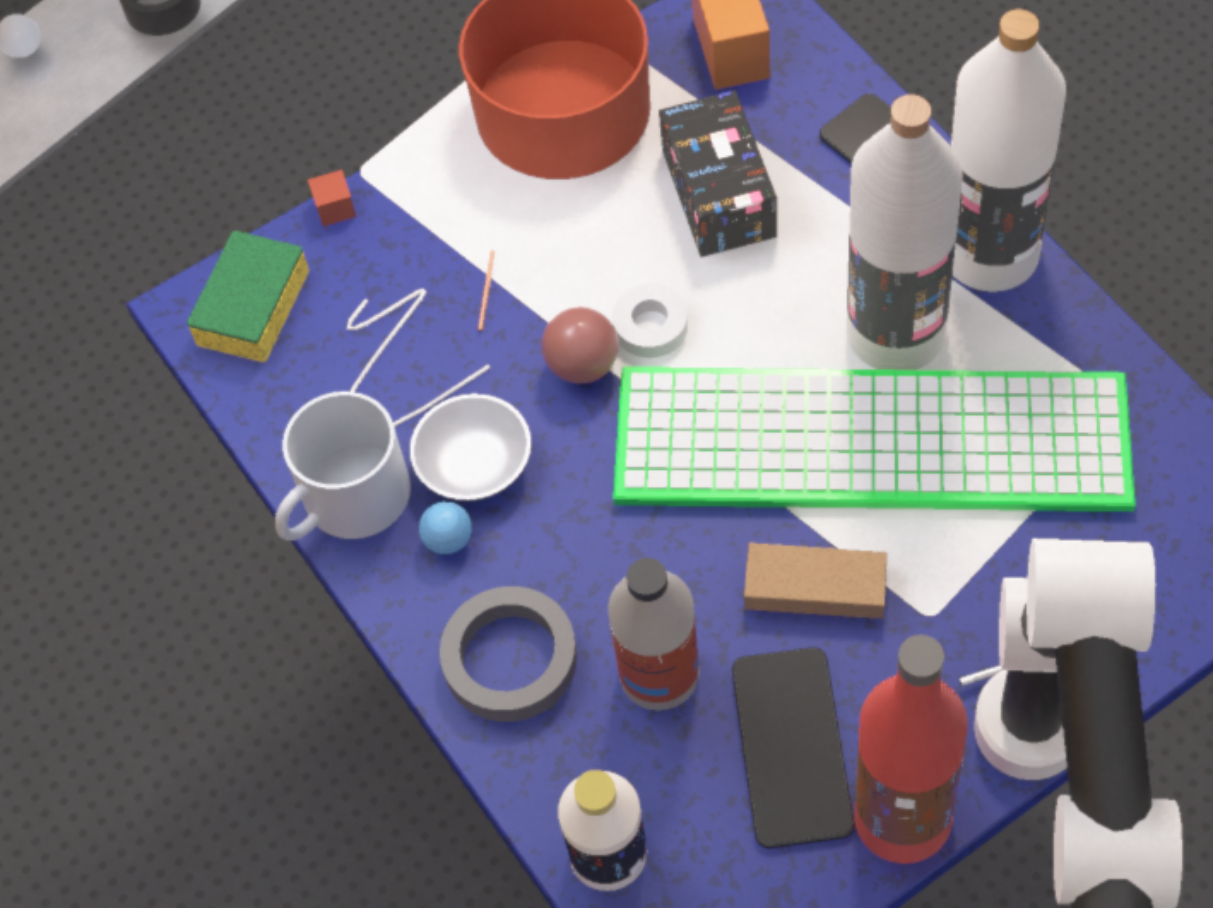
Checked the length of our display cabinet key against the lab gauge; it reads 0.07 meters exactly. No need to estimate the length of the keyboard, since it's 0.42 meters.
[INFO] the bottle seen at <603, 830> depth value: 1.57 meters
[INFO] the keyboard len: 0.42 meters
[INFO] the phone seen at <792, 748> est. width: 0.07 meters
